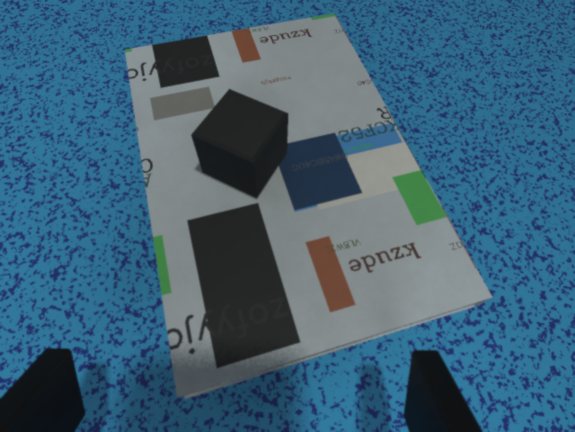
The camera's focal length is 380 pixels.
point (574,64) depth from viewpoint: 22.1 cm.
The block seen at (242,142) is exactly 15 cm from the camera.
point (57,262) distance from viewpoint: 17 cm.
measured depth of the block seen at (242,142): 15 cm.
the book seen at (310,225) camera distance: 16.6 cm.
